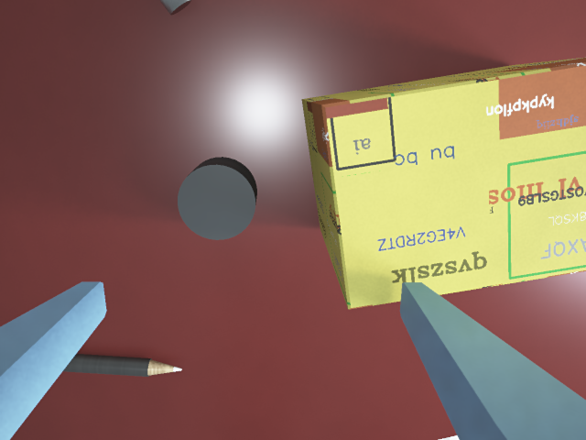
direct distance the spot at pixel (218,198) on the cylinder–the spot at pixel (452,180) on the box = 9.7 cm.
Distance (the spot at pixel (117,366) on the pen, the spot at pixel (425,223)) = 17.1 cm.
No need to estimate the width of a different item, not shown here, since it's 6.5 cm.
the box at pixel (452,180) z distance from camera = 12.2 cm.
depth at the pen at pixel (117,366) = 21.7 cm.
